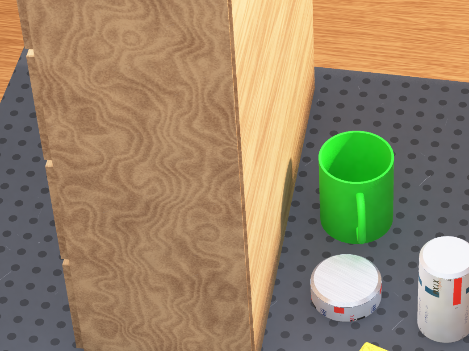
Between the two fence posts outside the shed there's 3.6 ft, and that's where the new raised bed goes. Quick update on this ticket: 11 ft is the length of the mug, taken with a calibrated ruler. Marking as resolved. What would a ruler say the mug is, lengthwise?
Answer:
About 0.5 ft, going by the photo. Is 11 ft a typo?
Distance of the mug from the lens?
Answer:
7.4 ft
